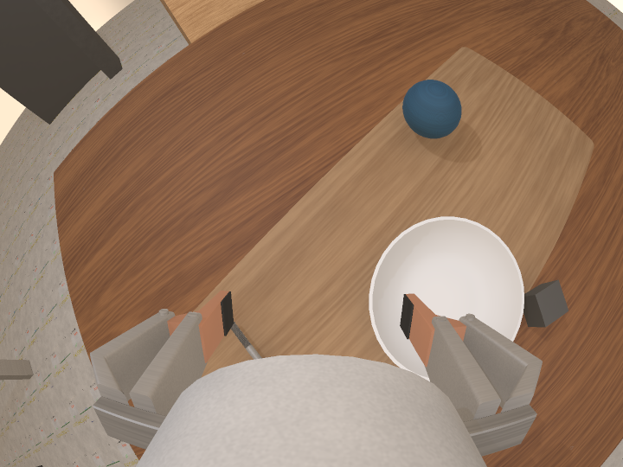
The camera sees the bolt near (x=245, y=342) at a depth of 26.4 cm.
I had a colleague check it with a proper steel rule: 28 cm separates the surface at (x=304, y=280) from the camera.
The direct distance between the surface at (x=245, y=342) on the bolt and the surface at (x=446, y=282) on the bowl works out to 20.2 cm.
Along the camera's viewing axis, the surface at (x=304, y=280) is 28 cm out.
